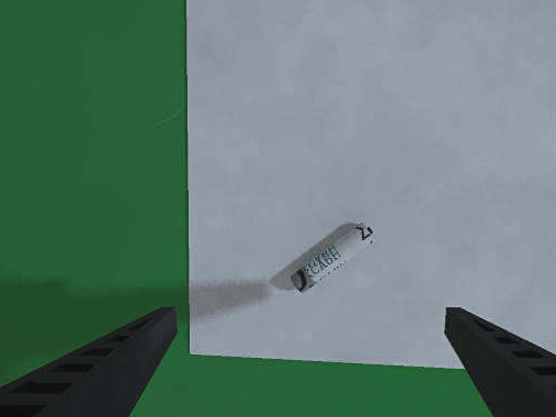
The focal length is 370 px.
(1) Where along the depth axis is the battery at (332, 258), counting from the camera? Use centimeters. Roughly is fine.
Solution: 17
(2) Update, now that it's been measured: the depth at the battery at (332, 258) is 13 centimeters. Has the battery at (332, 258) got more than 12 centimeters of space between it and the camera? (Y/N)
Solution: Y
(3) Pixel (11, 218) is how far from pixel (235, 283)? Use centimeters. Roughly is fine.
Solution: 9
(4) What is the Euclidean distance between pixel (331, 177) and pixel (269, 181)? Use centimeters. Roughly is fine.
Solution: 2
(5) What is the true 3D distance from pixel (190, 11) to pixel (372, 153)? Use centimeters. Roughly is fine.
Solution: 8
